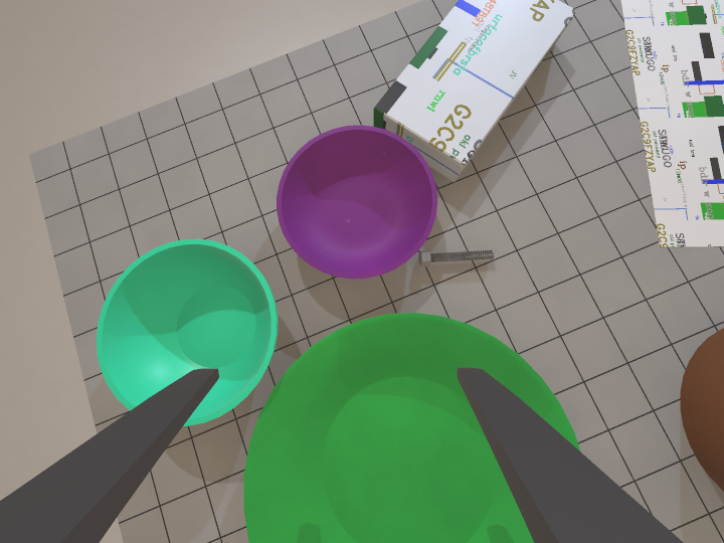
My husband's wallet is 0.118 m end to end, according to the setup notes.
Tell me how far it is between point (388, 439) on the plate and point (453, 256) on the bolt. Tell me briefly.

The distance is about 0.116 m.

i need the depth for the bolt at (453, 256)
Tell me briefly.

0.18 m.

